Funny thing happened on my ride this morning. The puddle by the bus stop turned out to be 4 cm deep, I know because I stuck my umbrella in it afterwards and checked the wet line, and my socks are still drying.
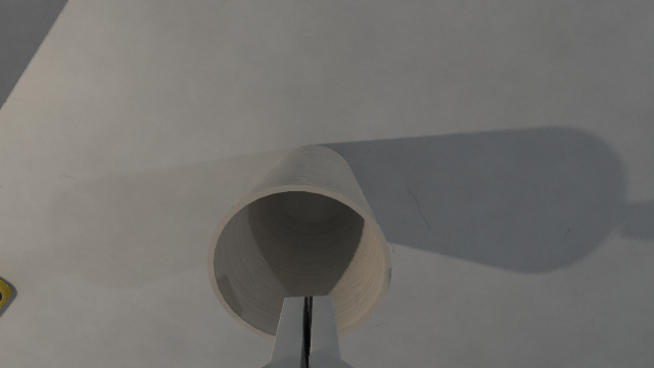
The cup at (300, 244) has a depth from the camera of 27.9 cm.
